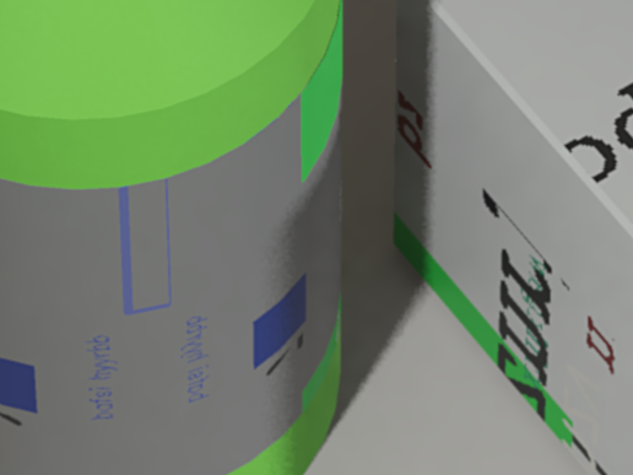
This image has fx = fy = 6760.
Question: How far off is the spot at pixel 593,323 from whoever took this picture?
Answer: 33.8 inches

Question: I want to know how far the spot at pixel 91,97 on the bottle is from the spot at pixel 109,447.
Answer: 2.9 inches

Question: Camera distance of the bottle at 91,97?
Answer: 31.3 inches

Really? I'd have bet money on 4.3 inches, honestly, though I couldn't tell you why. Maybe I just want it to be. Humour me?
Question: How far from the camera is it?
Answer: 31.3 inches

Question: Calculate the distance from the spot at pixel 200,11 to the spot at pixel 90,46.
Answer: 0.5 inches

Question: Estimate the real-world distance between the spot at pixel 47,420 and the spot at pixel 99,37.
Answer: 2.9 inches

